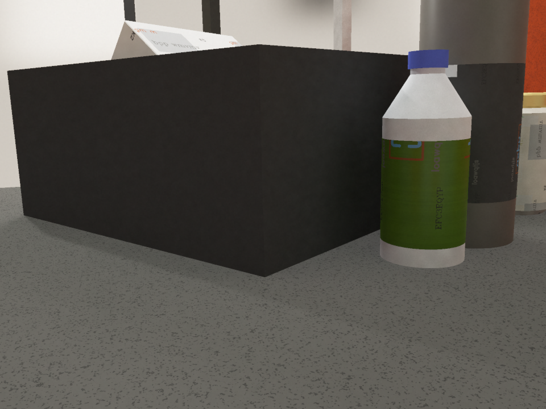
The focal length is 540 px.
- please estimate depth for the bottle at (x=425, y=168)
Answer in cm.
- 41.1 cm
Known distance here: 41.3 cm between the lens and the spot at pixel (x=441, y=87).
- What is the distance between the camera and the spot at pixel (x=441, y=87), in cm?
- 41.3 cm
